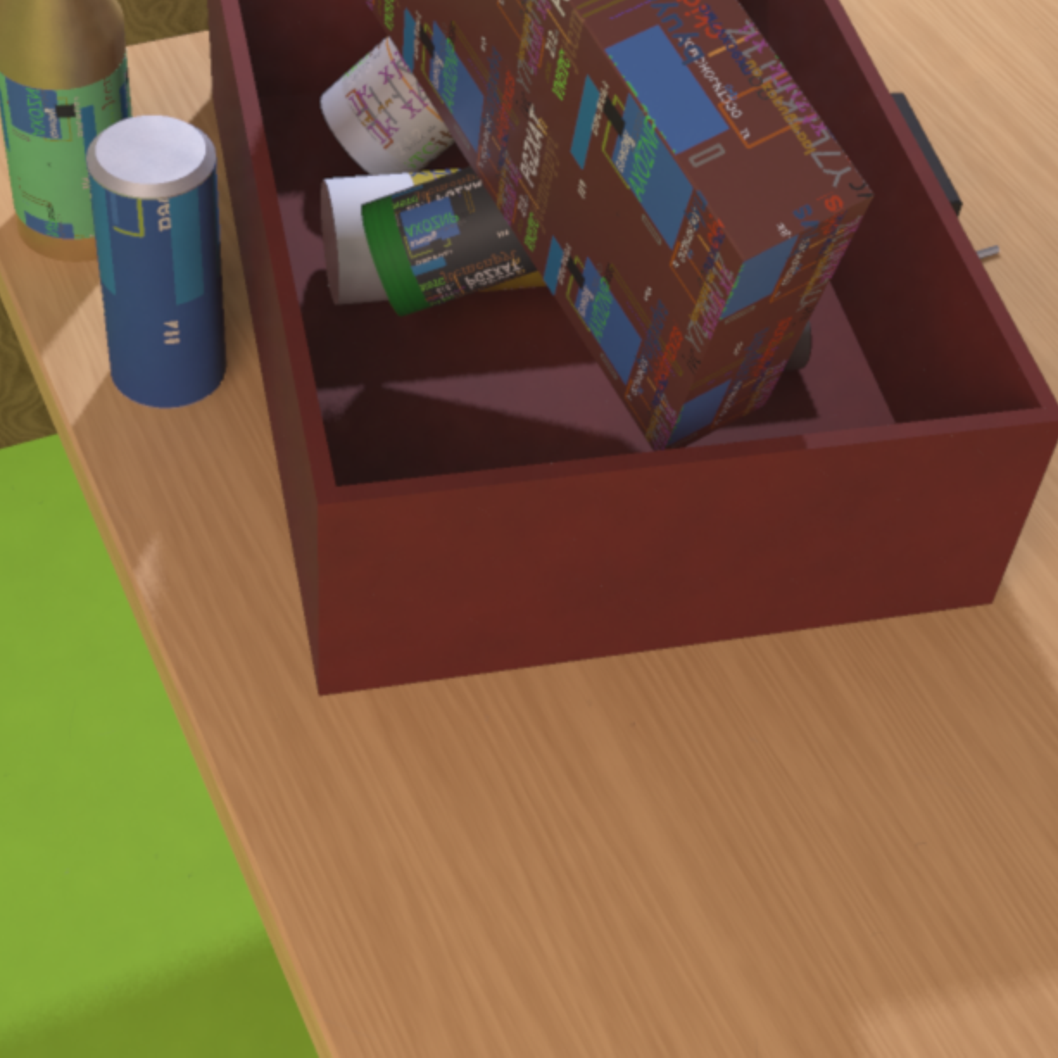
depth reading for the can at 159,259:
82.5cm
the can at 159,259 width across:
5.2cm
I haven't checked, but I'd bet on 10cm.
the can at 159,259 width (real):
5.2cm
